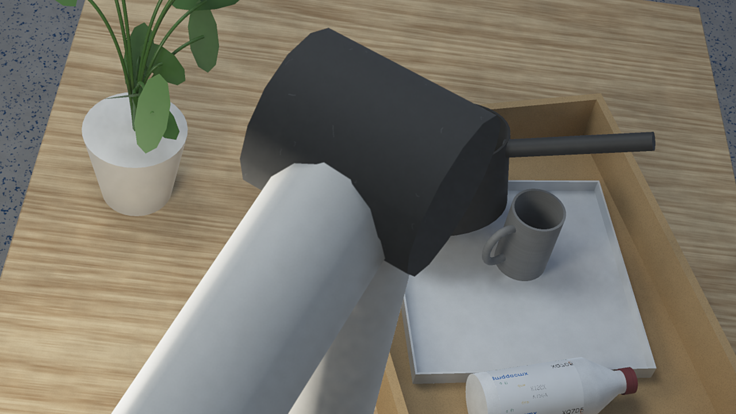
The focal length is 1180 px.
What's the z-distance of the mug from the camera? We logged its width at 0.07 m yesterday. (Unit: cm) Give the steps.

Physical span = 7.0 cm (from the question)
Edge pixels: (505, 221), (552, 248)
Span in the image = √((552 − 505)² + (248 − 221)²) = 54 px
Depth = focal length × physical span ÷ span in the image = 1180 × 7.0 ÷ 54 = 153.0 cm
